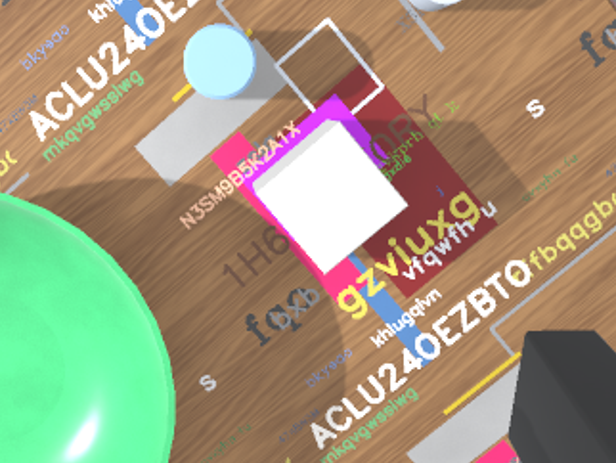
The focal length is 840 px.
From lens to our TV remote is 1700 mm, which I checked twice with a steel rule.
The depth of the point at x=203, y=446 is 419 mm.
